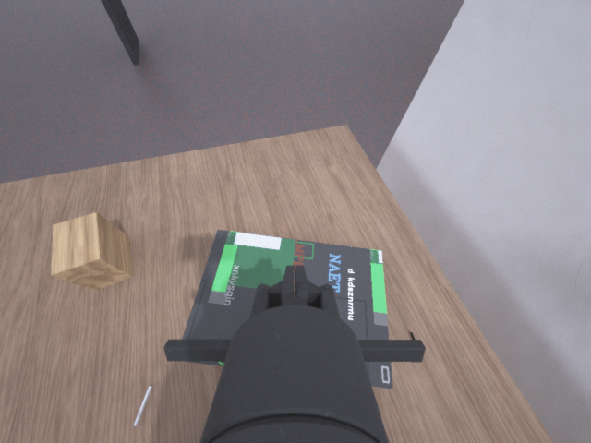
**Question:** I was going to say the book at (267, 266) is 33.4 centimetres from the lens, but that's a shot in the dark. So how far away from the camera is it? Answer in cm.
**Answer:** Around 28.2 centimetres

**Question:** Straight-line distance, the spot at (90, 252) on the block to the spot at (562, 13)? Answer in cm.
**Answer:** Around 57.4 centimetres

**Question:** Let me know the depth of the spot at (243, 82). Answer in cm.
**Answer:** Around 206.6 centimetres

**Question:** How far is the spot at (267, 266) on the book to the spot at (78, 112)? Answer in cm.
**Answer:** Around 235.3 centimetres

